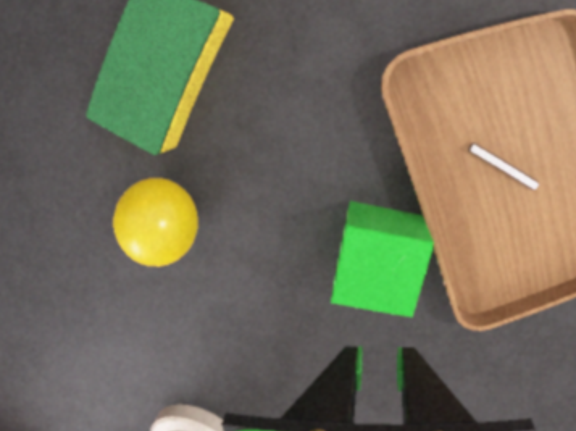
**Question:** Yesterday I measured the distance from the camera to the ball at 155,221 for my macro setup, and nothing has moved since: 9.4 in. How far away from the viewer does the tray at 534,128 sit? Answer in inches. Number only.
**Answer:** 8.9

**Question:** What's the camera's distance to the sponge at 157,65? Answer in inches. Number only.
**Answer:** 9.2

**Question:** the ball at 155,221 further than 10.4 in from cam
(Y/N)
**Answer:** N

